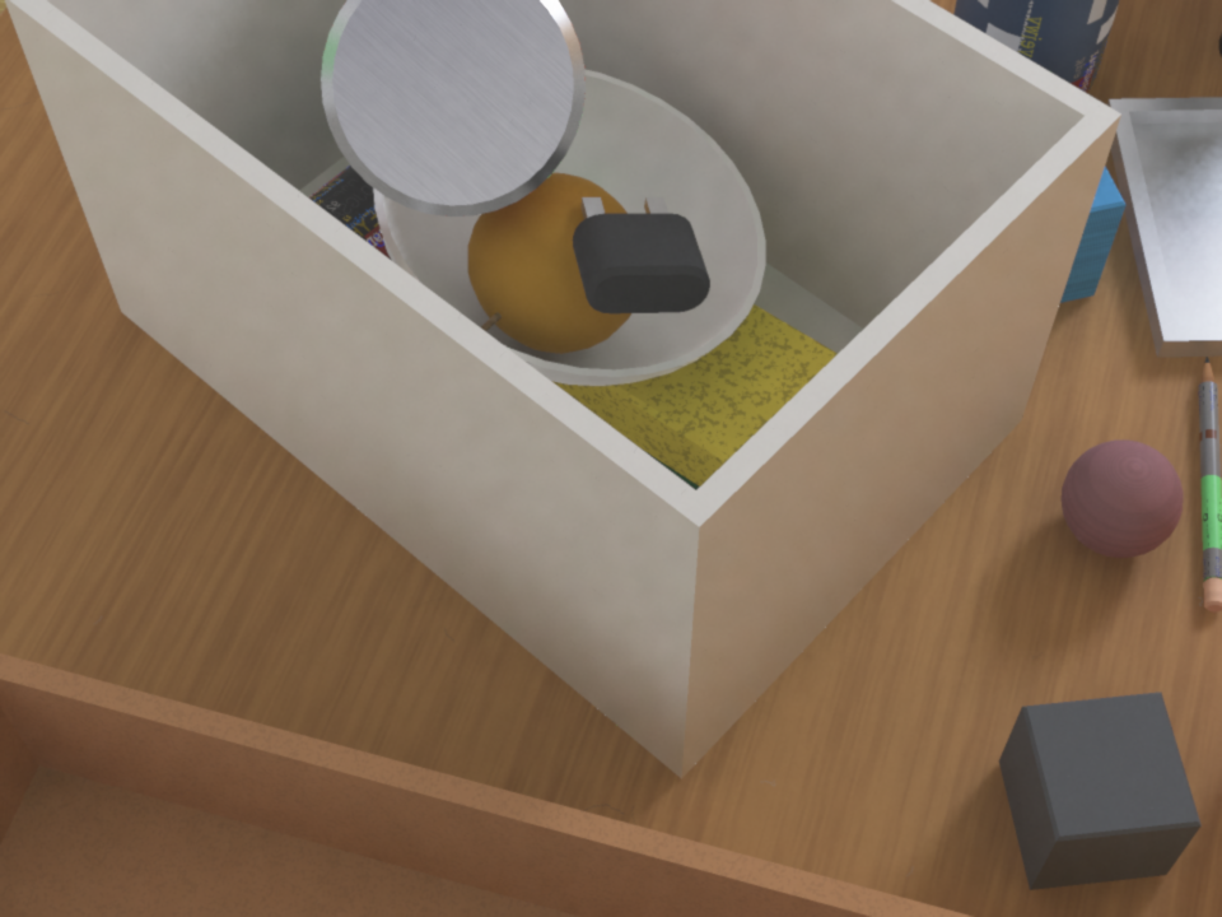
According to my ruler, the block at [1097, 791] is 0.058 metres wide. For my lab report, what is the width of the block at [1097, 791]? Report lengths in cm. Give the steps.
Physical size ≈ 5.8 cm (your figure)
There's nothing to calculate: the width is 5.8 cm.
